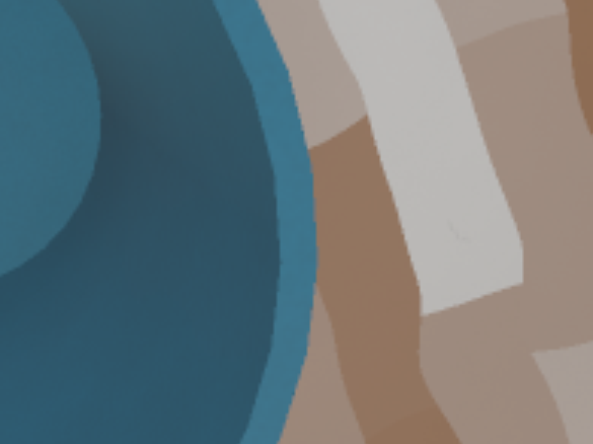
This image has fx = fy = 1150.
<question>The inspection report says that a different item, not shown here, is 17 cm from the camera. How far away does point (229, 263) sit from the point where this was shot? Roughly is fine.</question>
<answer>about 11 cm</answer>
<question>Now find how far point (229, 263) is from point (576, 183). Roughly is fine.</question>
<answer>about 11 cm</answer>
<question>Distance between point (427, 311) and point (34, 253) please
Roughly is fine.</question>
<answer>about 7 cm</answer>
